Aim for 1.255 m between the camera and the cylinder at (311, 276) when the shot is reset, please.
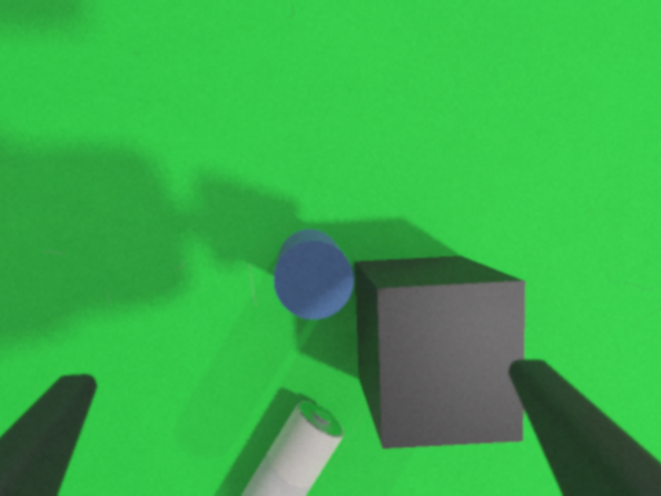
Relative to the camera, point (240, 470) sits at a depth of 0.185 m.
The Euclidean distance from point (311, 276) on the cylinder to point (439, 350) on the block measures 0.043 m.
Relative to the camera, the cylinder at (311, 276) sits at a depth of 0.136 m.
